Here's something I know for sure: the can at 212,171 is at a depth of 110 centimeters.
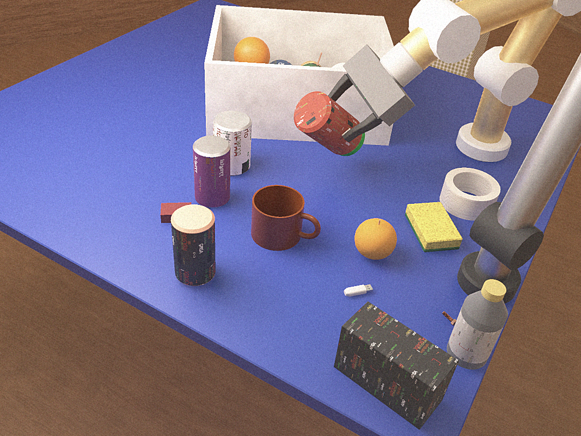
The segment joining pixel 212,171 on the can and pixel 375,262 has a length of 34.2 centimeters.
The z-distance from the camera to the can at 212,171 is 110 centimeters.
